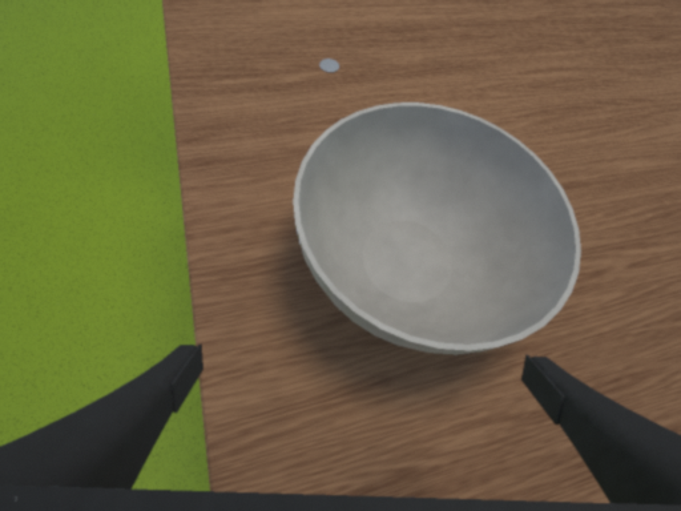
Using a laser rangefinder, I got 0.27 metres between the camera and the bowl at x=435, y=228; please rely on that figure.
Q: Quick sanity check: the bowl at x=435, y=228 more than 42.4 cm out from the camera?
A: No
